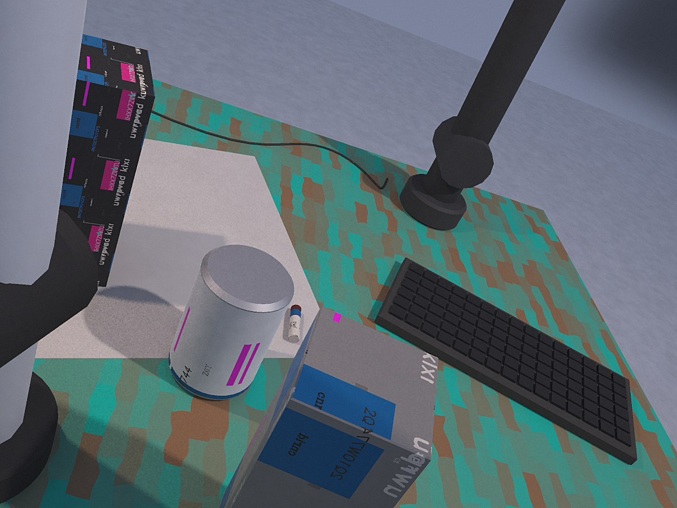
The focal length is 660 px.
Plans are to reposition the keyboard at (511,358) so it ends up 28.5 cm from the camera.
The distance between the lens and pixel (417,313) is 70.9 cm.
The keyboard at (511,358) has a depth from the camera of 71.4 cm.
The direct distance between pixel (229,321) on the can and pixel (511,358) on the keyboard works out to 36 cm.
